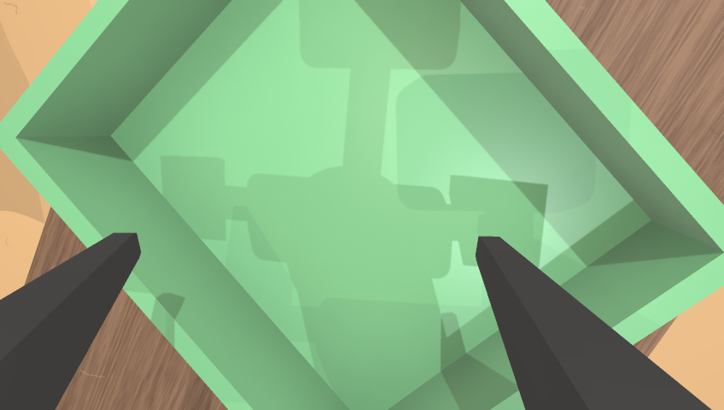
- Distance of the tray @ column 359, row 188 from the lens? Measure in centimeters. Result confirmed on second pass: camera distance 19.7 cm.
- 19.7 cm.
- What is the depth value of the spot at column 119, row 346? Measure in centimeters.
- Roughly 23.5 cm.
